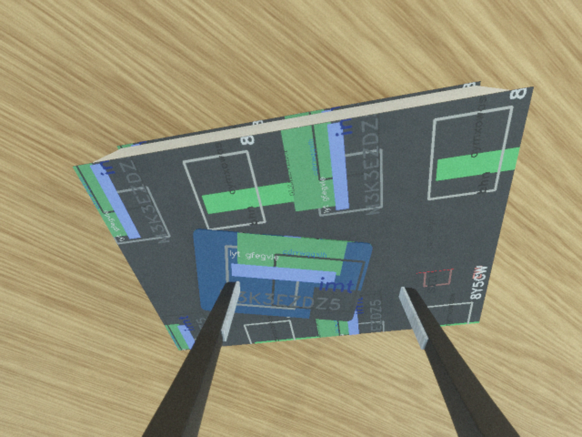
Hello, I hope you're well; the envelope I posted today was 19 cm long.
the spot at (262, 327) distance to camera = 16 cm
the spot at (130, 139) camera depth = 14 cm
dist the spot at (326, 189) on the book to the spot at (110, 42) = 12 cm
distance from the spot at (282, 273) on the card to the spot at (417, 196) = 7 cm
